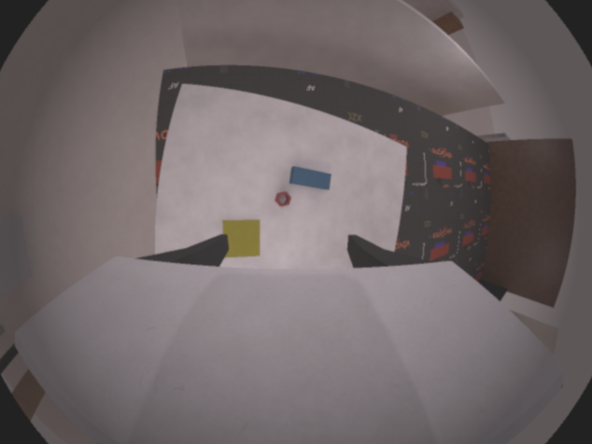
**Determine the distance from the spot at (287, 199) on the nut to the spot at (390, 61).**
~698mm

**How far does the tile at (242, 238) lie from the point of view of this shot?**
~369mm

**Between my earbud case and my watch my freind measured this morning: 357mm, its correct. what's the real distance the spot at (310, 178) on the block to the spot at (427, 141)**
~441mm

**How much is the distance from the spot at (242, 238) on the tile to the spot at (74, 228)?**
~1285mm

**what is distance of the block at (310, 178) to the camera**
~386mm

